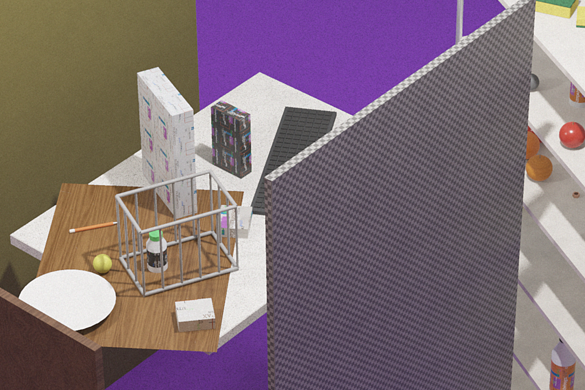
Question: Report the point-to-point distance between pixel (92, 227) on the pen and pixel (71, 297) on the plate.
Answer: I'd say 0.26 m.

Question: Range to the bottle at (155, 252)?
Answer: I'd estimate 5.22 m.

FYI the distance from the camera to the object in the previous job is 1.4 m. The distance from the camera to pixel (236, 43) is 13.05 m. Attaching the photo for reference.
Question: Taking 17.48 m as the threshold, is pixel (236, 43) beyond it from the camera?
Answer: No.

